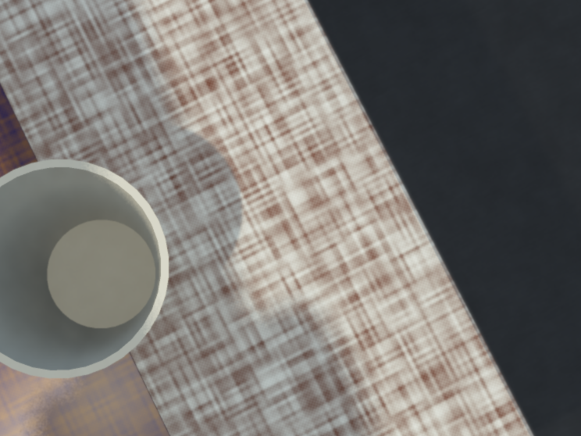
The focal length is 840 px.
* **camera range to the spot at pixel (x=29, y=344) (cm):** 33.2
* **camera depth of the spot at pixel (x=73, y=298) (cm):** 39.4
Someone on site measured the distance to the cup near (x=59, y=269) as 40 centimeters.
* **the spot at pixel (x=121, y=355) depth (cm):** 31.4
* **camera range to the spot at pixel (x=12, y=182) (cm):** 32
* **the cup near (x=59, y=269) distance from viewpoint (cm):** 40
